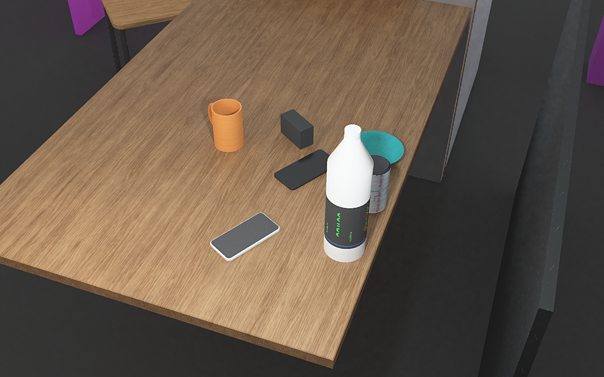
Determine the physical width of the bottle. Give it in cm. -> 8 cm
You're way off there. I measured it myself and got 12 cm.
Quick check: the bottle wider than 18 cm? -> no
